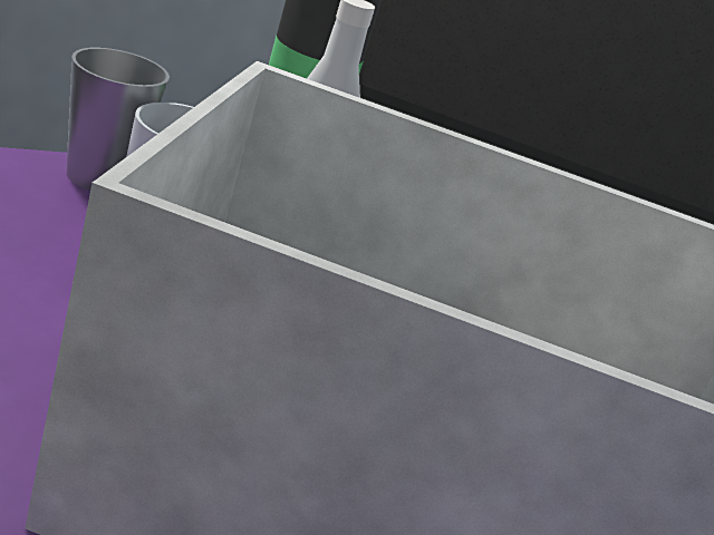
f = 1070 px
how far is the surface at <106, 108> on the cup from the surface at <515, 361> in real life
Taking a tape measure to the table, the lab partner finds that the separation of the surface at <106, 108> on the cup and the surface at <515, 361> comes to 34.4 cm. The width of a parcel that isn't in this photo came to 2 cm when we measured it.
34.4 cm
